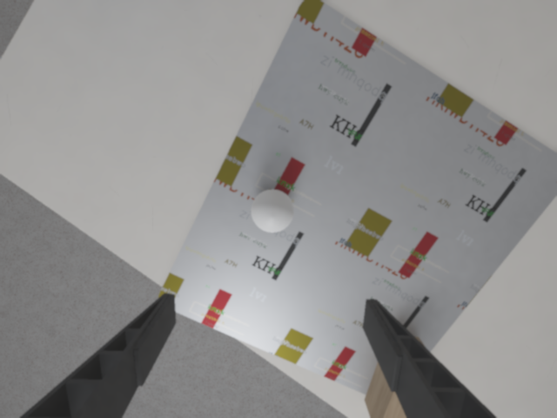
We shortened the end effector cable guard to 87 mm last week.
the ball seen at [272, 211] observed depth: 271 mm
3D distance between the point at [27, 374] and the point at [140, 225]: 1837 mm
